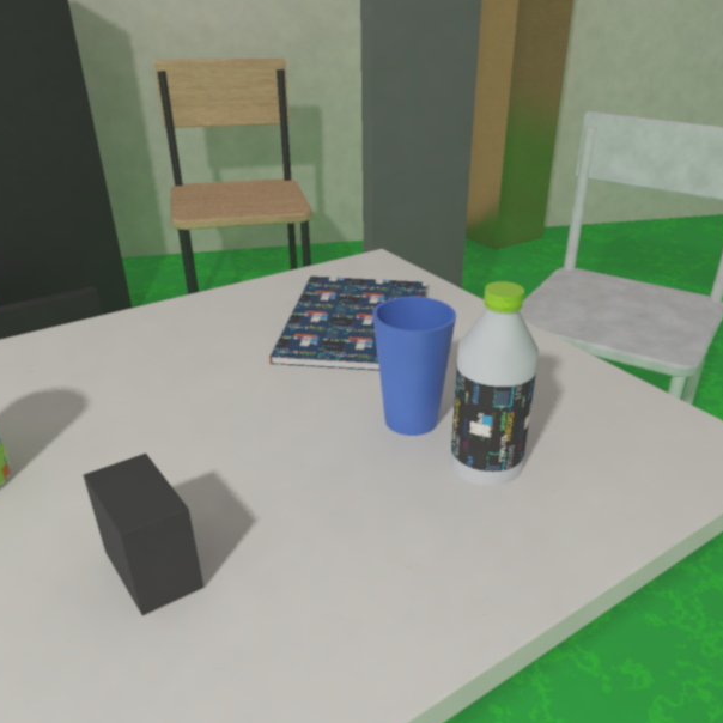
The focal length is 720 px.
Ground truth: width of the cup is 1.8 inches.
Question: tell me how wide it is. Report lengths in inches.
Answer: 1.8 inches

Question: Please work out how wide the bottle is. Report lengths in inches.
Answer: 1.8 inches

